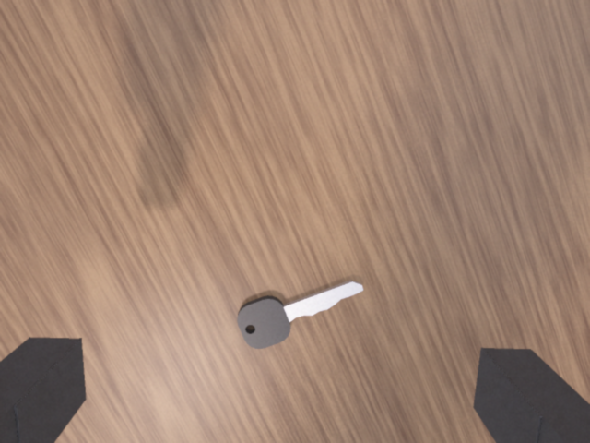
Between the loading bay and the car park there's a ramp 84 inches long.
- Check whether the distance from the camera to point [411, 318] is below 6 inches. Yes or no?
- No
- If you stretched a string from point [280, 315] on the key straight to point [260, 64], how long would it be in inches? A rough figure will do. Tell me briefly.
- Somewhere around 4 inches.
